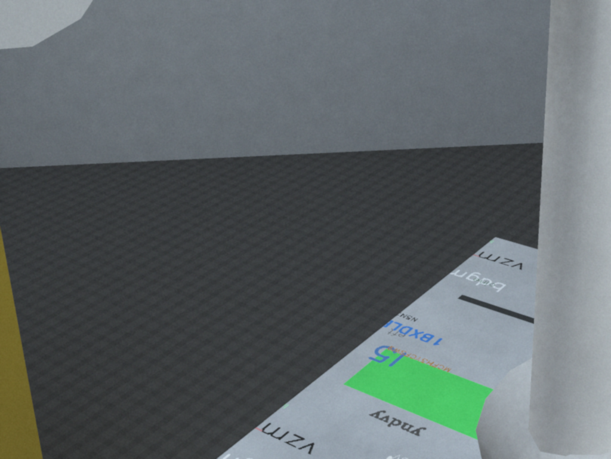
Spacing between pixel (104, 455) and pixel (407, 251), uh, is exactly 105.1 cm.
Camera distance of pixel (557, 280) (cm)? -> 42.1 cm
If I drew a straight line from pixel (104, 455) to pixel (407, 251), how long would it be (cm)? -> 105.1 cm
